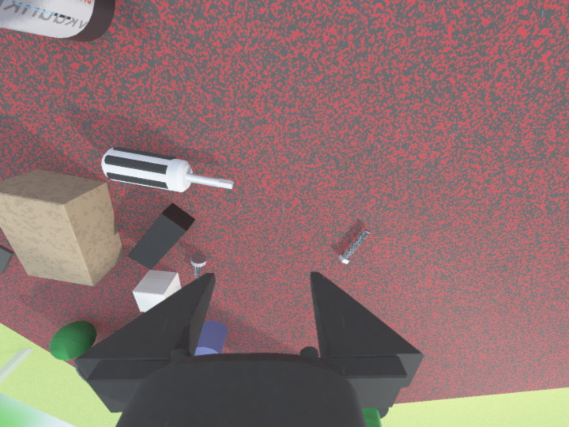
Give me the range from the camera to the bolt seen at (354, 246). The z-distance from the camera to the bolt seen at (354, 246) is 7.7 inches.
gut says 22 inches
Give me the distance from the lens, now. The z-distance from the camera to the bolt seen at (354, 246) is 7.7 inches.
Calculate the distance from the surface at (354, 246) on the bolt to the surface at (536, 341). The Euclidean distance from the surface at (354, 246) on the bolt to the surface at (536, 341) measures 10.7 inches.
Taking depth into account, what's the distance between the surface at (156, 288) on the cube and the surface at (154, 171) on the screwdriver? Going straight from the surface at (156, 288) on the cube to the surface at (154, 171) on the screwdriver covers 4.9 inches.
